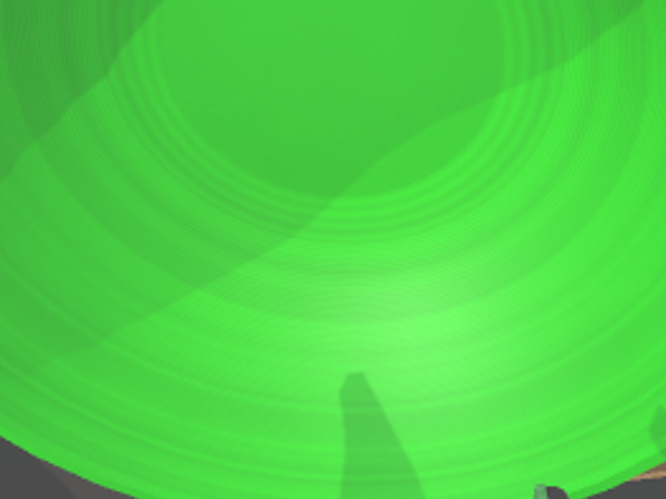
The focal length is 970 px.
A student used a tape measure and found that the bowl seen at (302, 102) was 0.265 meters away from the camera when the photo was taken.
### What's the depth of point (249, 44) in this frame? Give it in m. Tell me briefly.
0.255 meters from the camera.

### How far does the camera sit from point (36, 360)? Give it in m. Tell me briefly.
That's 0.267 meters.

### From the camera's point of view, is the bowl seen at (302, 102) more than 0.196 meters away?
Yes.

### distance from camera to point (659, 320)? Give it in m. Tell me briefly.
That's 0.241 meters.

